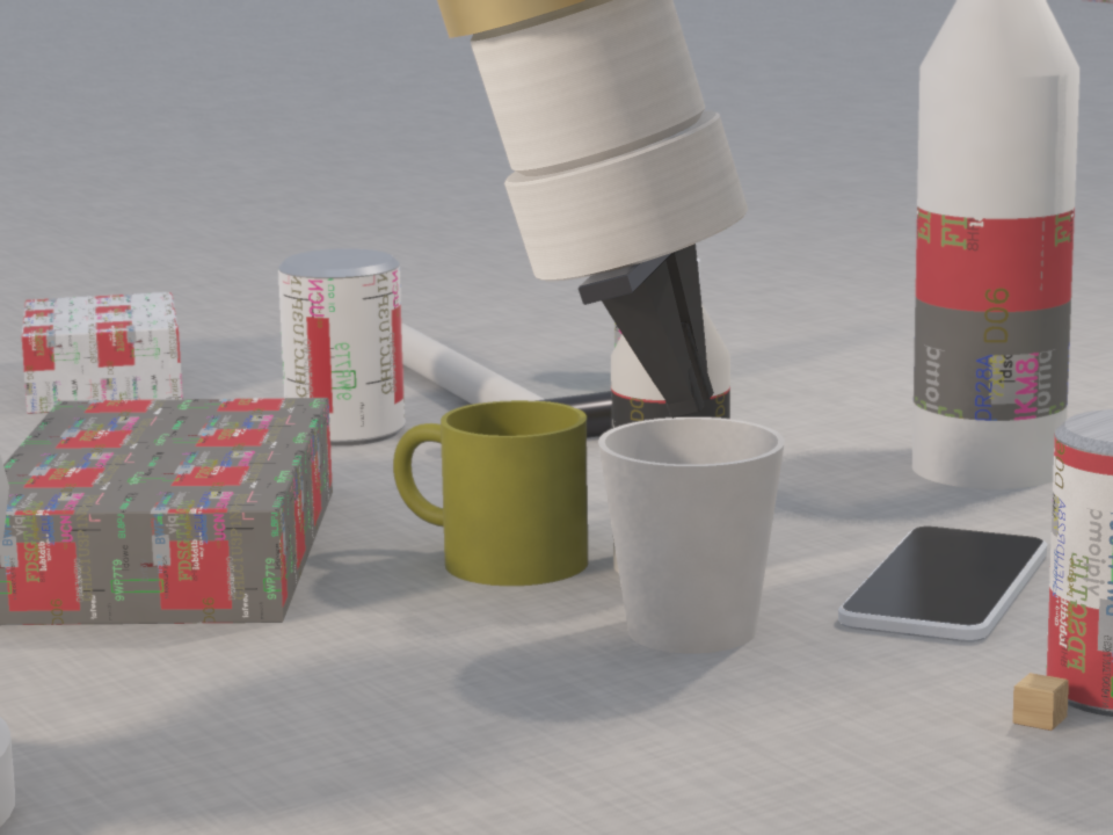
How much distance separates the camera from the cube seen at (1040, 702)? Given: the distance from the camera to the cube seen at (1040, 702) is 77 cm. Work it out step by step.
Distance from the camera = 77.0 cm (your figure)
There's nothing to calculate: the depth is 77.0 cm.
